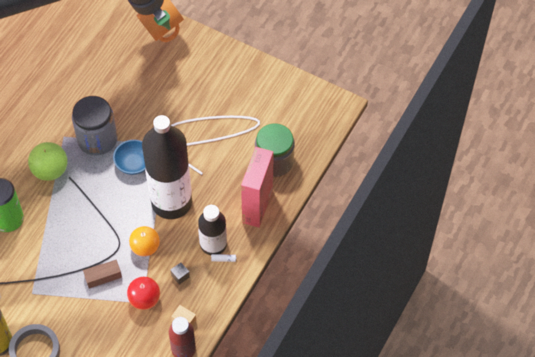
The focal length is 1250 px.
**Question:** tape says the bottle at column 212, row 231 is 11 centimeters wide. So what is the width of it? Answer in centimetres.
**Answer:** 11 centimeters

